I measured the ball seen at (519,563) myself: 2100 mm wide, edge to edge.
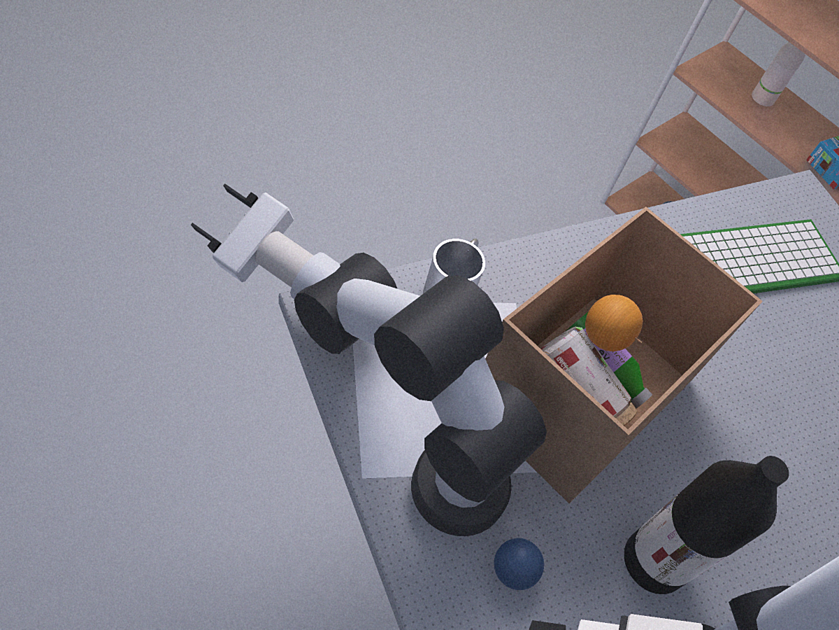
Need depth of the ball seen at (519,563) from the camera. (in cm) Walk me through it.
2100 mm can't be right, so I'll go by the picture.
Physical size ≈ 6.1 cm
Opposite edges: (494, 564), (544, 564)
Apparent size = 544 − 494 = 50 px
Focal length ≈ 840 px
Distance = focal length × physical size / apparent size = 840 × 6.1 / 50 = 102.5 cm
